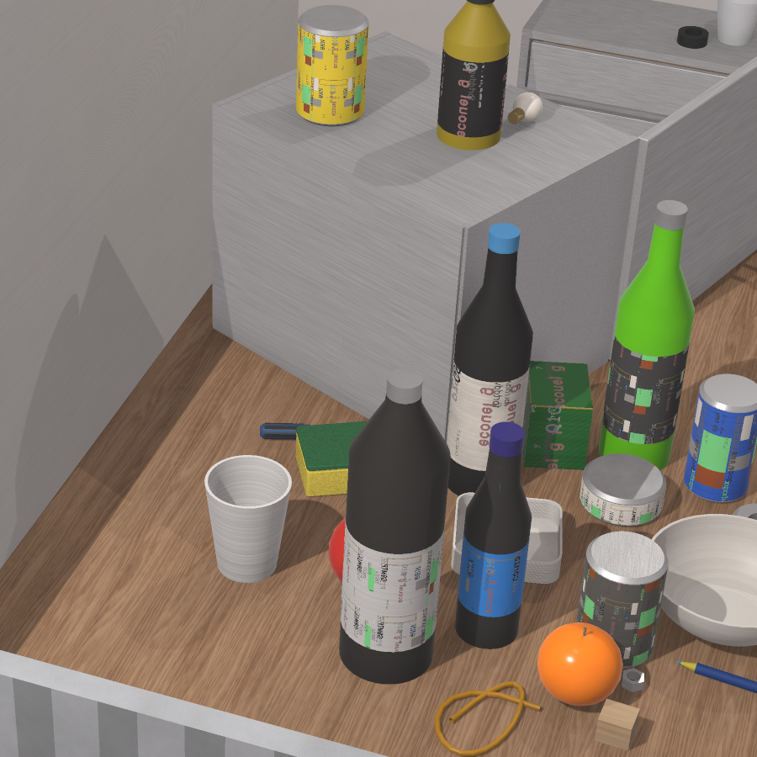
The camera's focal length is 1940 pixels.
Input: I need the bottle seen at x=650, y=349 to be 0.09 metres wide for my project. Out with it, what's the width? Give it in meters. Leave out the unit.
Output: 0.07
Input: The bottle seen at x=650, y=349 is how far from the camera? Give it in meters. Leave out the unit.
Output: 1.96
